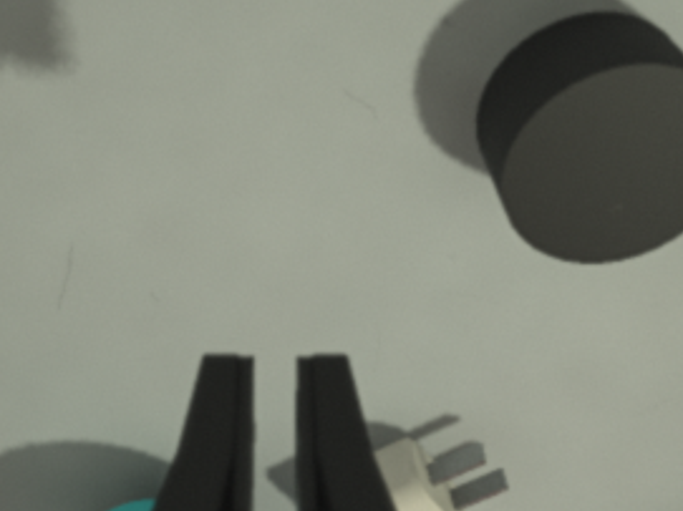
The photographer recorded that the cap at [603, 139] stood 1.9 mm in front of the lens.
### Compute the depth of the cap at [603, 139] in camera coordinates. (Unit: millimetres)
1.9 mm can't be right. It looks like about 165 mm.

